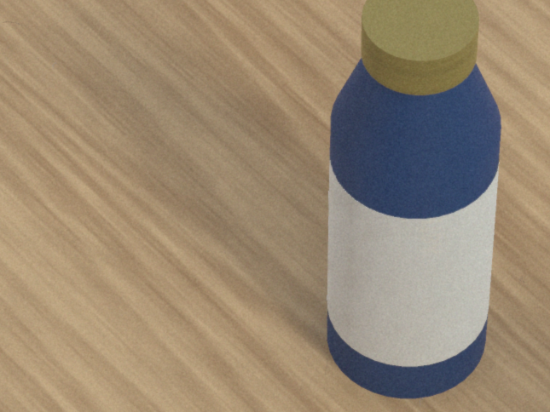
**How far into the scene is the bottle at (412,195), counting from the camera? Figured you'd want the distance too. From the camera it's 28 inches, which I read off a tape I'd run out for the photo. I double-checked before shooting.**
28 inches.

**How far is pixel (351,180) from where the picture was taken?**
Approximately 28.2 inches.

